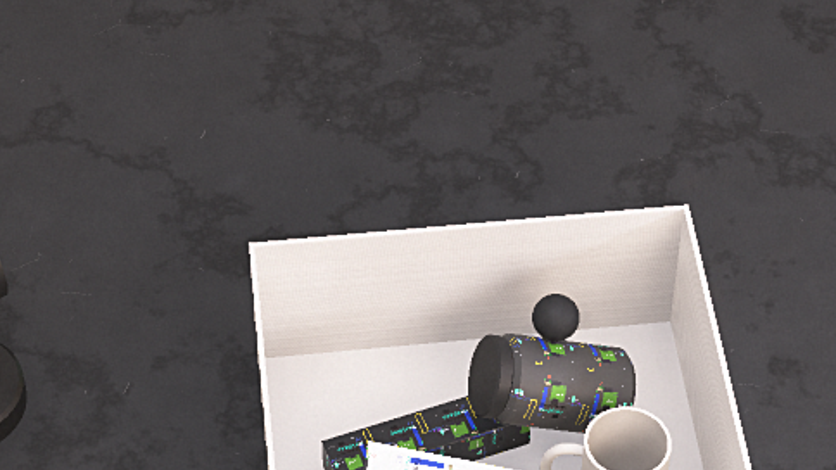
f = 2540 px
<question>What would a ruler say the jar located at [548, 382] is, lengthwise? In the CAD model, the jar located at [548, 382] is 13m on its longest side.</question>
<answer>It looks closer to 0.15m, so I'd double-check that 13m.</answer>
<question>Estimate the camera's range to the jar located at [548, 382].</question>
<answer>Roughly 2.24m from the viewpoint.</answer>
